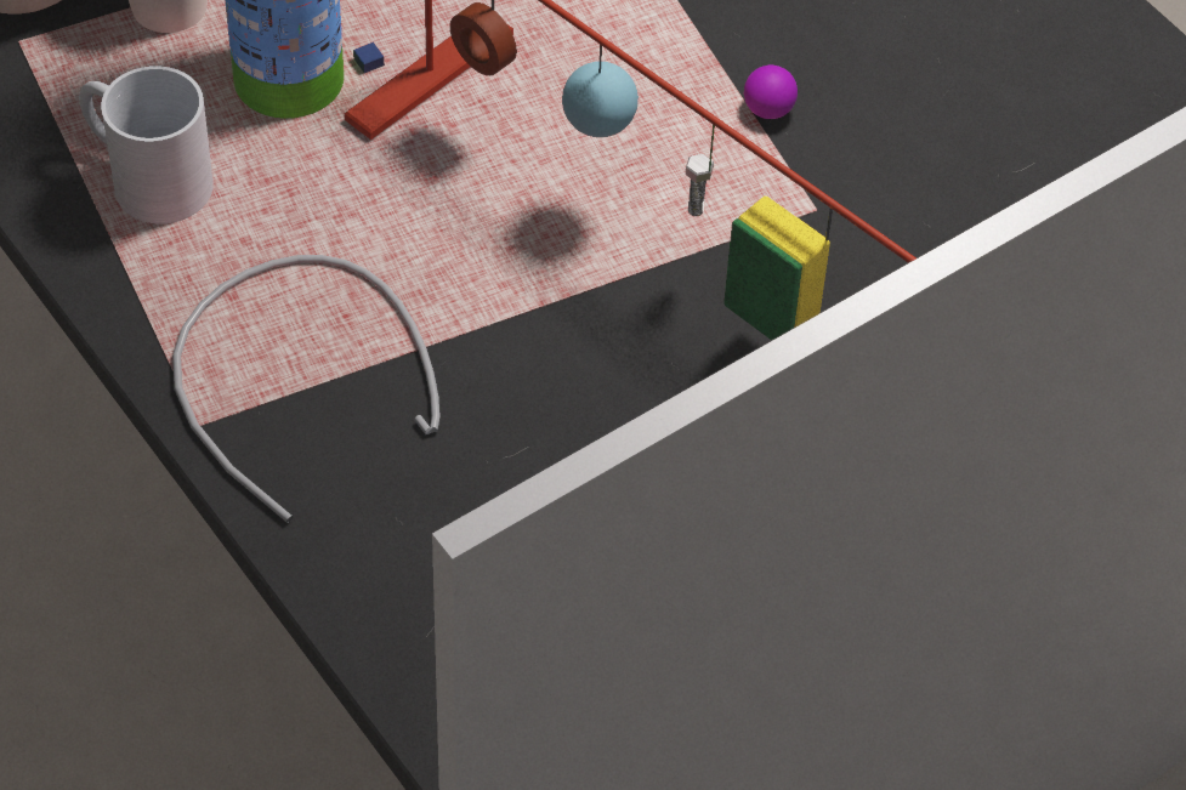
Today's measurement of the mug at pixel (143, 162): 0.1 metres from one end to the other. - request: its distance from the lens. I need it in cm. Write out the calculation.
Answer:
Actual span ~ 10.0 cm (your figure)
Edges: (133, 71), (174, 221)
Span in the image = sqrt((174 - 133)**2 + (221 - 71)**2) = 156 px
Focal length ~ 2800 px
Distance = focal length * actual span / span in the image = 2800 * 10.0 / 156 = 179.5 cm
